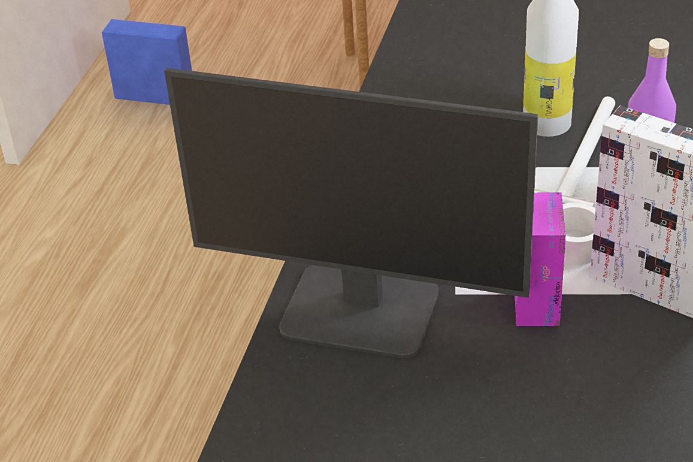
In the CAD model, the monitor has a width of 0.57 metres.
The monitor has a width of 0.57 metres.
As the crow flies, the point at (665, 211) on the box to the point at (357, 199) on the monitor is 0.49 metres.
